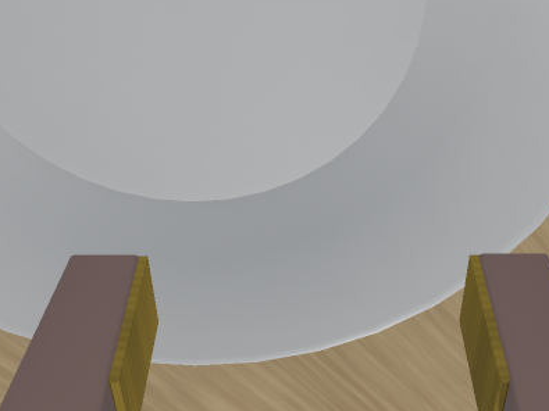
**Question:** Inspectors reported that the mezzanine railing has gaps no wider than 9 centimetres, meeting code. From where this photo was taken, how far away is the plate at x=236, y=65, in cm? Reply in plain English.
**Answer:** The distance between the lens and the plate at x=236, y=65 is 18.2 centimetres.

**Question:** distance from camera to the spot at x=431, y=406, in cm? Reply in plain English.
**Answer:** The scene depth at the spot at x=431, y=406 is 26.1 centimetres.

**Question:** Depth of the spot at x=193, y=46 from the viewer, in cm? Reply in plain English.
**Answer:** The depth of the spot at x=193, y=46 is 17.9 centimetres.

